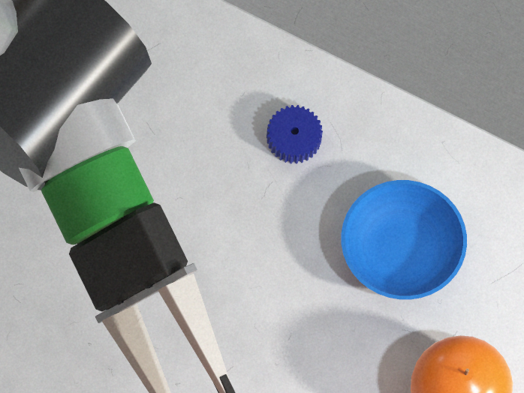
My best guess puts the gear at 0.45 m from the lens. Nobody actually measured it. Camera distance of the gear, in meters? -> Roughly 2.44 m
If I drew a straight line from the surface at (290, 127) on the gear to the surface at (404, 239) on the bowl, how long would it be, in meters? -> Roughly 0.12 m
